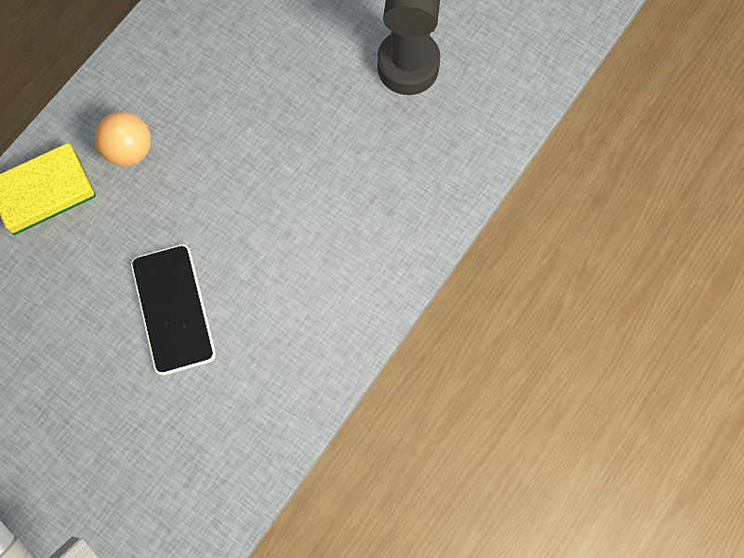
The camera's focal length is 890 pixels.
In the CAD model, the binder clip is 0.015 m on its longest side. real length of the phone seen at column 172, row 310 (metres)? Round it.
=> The overall length of the phone seen at column 172, row 310 works out to 0.15 m.
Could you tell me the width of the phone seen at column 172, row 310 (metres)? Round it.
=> The span of the phone seen at column 172, row 310 from edge to edge is 0.07 m.
